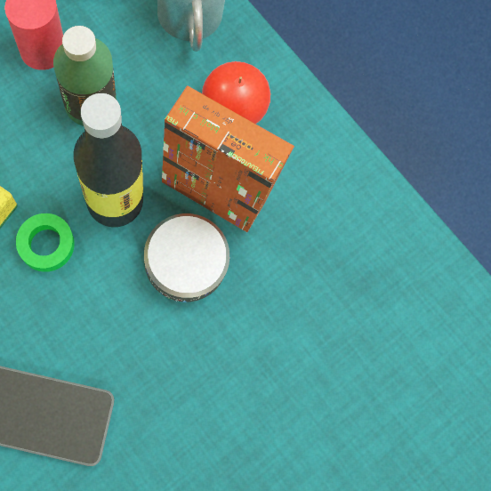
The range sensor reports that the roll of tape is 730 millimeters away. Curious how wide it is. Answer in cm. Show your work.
Distance from the camera ~ 73.0 cm (from the question)
Edge pixels: (19, 255), (70, 229)
Size in pixels = sqrt((70 - 19)**2 + (255 - 229)**2) = 57 px
Focal length ~ 730 px
Real size = distance from the camera * size in pixels / focal length = 73.0 * 57 / 730 = 5.7 cm
